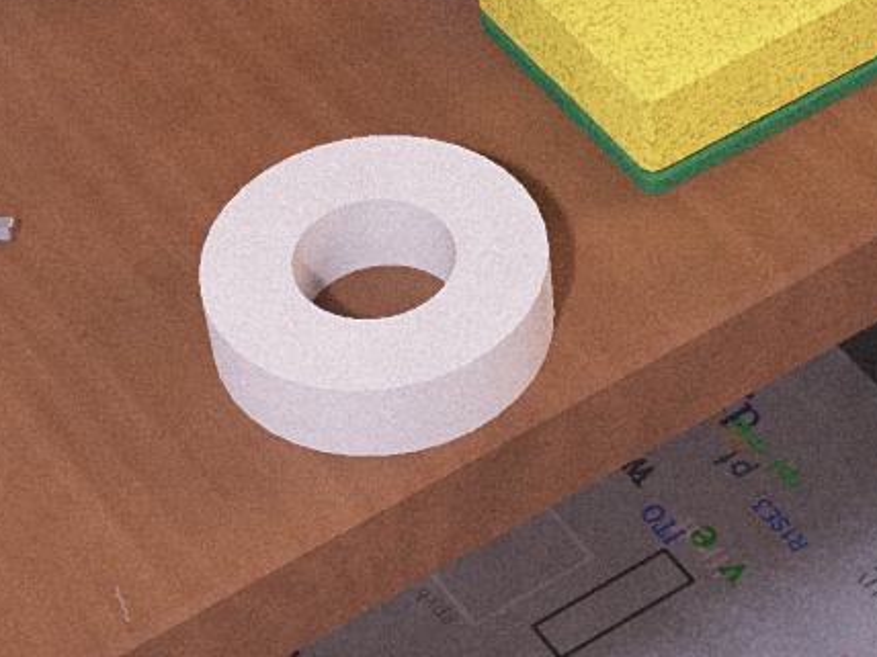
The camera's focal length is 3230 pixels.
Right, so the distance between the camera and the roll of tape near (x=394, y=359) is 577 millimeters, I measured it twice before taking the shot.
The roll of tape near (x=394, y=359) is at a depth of 577 millimeters.
